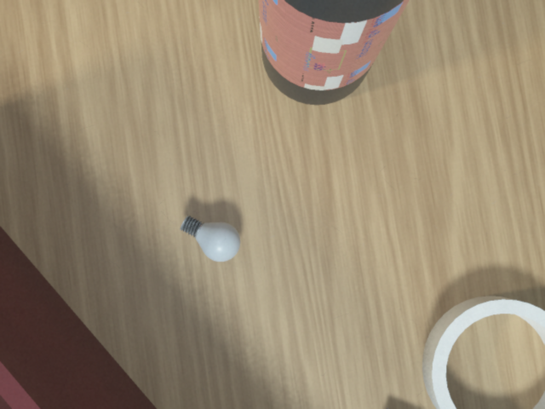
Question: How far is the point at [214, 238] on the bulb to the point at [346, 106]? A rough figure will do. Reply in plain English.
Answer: In the real scene, the point at [214, 238] on the bulb and the point at [346, 106] are separated by 5in, point to point.

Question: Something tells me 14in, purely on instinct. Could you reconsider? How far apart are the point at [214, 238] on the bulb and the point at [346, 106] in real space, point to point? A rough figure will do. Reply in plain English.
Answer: Straight-line distance, the point at [214, 238] on the bulb to the point at [346, 106]: 5in.

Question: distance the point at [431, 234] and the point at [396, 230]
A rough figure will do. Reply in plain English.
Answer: As the crow flies, the point at [431, 234] to the point at [396, 230] is 1in.

